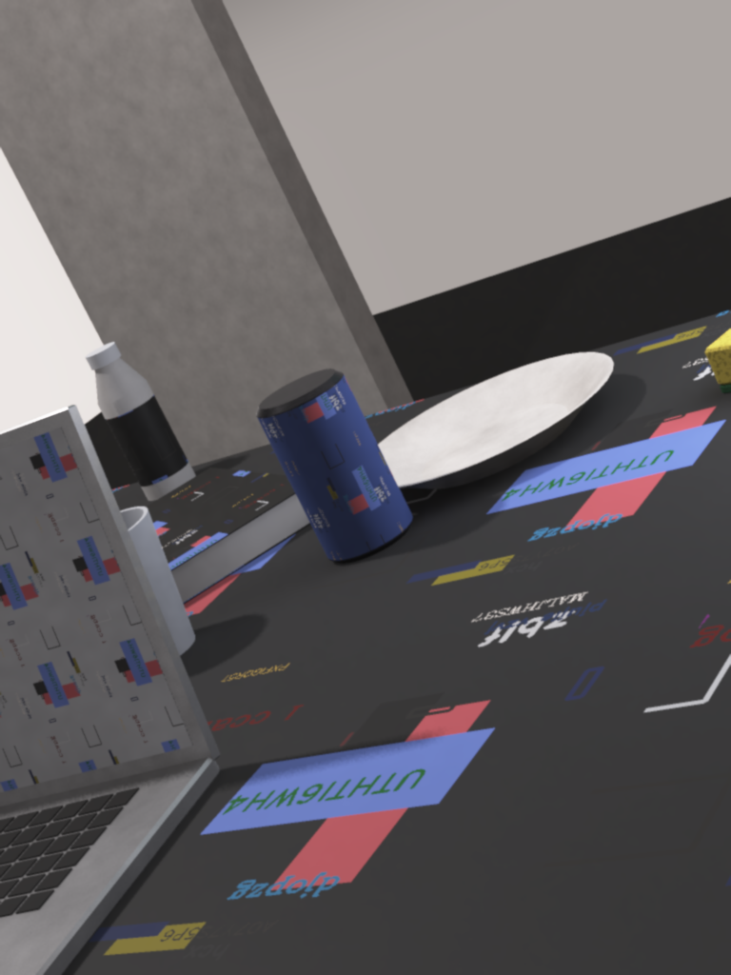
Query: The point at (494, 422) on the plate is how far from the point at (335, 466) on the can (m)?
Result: 0.21
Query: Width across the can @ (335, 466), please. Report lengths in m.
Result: 0.06
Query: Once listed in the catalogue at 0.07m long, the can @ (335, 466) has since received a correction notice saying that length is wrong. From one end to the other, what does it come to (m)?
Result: 0.13
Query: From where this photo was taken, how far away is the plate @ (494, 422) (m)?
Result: 1.46
